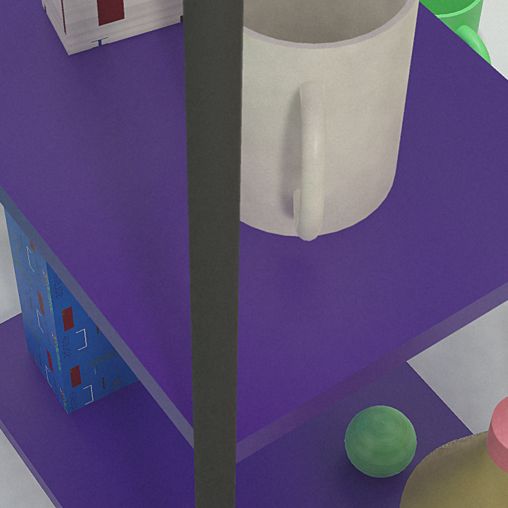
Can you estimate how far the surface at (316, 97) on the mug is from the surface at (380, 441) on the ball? About 35.1 cm.
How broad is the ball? Somewhere near 4.2 cm.
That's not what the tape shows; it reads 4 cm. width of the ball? 4 cm, going by the figure you gave.
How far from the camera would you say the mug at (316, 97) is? It's 57.2 cm away.
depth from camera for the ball It's 86.2 cm away.
